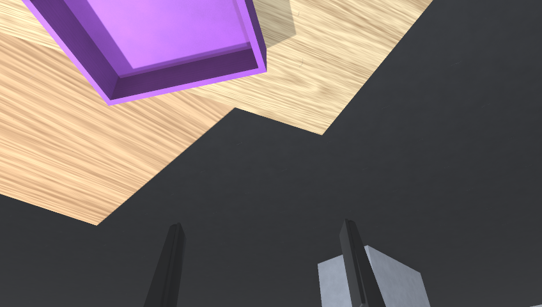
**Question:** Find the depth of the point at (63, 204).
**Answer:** 56.7 centimetres

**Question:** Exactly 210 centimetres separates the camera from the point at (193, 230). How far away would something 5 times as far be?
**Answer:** 1050 centimetres

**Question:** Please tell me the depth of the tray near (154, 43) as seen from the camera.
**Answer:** 33.7 centimetres

